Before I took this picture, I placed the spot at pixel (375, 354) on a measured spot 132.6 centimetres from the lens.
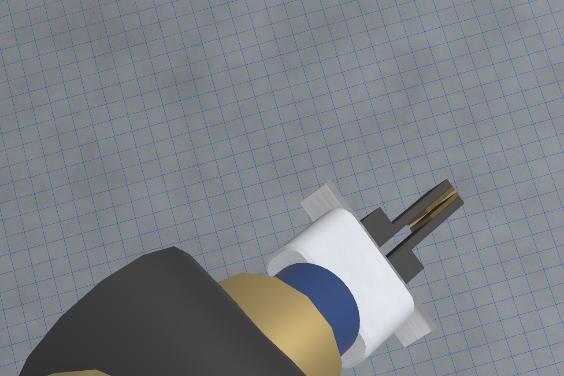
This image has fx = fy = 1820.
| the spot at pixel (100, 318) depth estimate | 73.8 centimetres |
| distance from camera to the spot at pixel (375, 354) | 132.6 centimetres |
